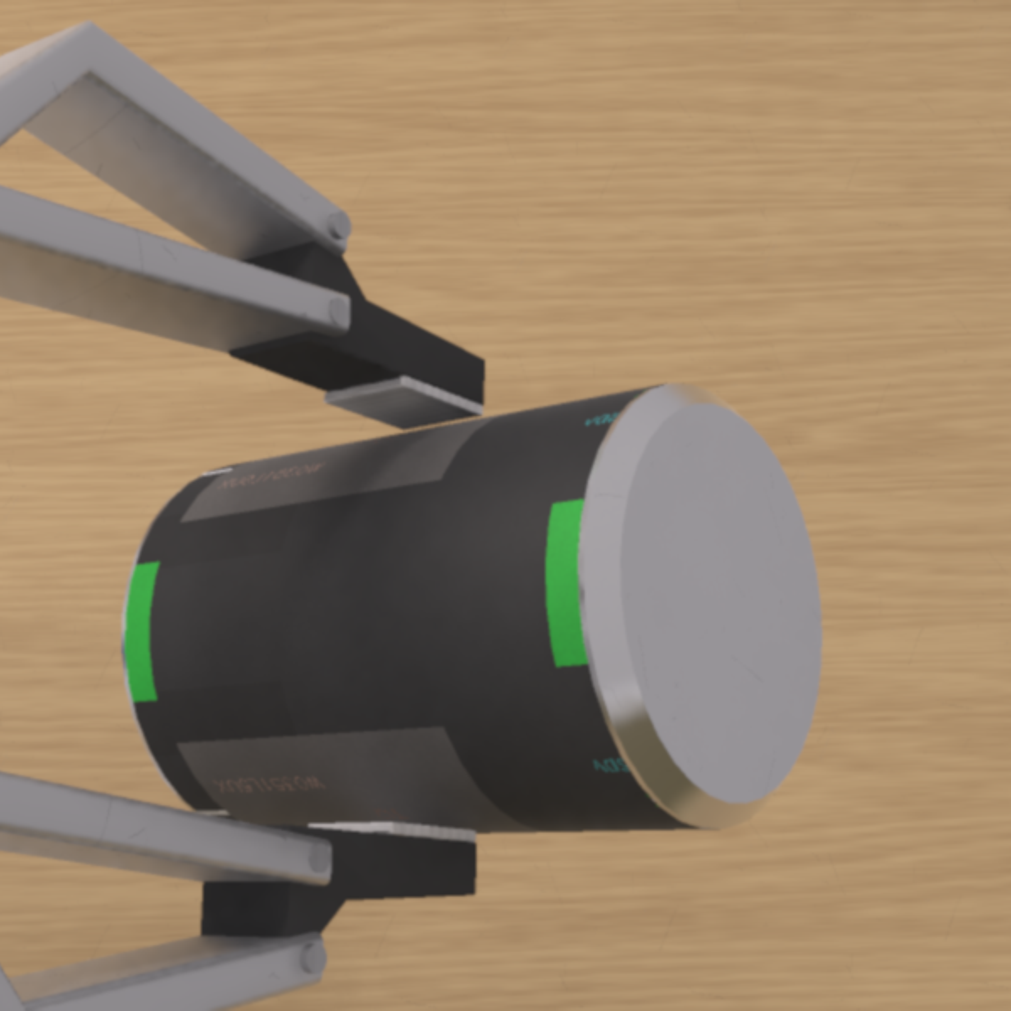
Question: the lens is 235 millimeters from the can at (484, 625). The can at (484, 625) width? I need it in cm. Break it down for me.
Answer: Depth ≈ 23.5 cm (your figure)
Endpoints: (467, 422), (475, 833)
Size in pixels = √((475 - 467)² + (833 - 422)²) = 411 px
Focal length ≈ 1910 px
Real size = depth × size in pixels / focal length = 23.5 × 411 / 1910 = 5.1 cm
